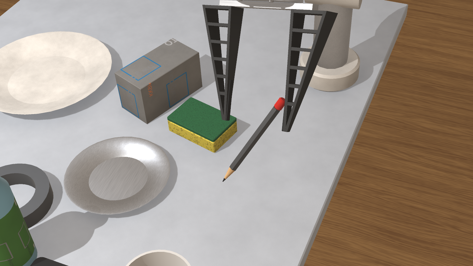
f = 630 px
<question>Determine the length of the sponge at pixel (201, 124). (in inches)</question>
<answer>3.9</answer>
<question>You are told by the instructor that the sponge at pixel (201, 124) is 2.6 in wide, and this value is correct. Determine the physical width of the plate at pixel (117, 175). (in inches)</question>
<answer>6.1</answer>
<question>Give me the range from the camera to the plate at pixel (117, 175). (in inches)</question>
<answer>36.6</answer>
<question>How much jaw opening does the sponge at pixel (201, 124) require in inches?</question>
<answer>2.6</answer>
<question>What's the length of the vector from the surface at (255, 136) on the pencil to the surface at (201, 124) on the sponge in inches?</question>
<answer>15.6</answer>
